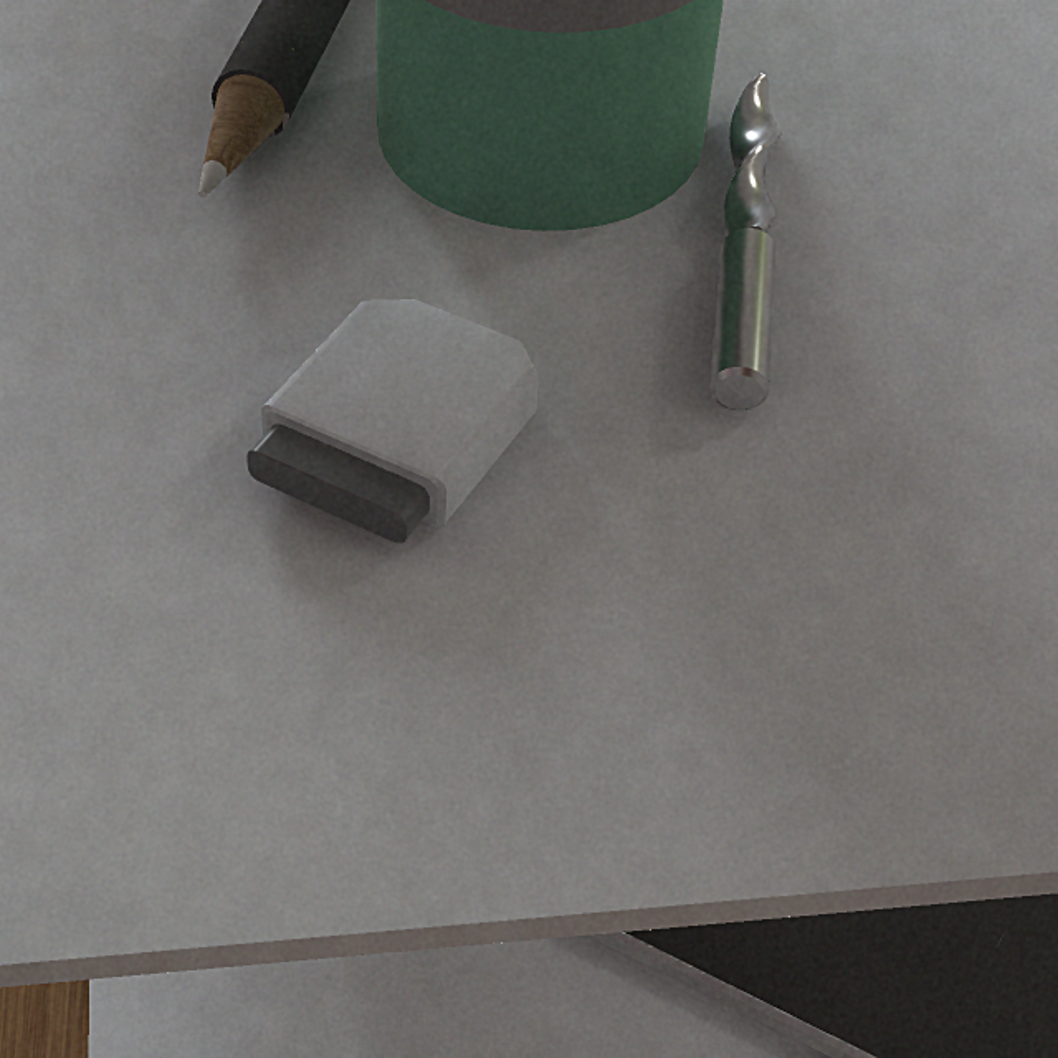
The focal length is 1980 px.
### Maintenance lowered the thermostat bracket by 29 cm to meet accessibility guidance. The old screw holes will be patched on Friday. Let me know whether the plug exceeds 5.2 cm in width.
no

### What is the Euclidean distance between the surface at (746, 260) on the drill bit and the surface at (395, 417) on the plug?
Somewhere around 6.9 cm.

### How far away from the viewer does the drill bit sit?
About 32.5 cm from the camera.

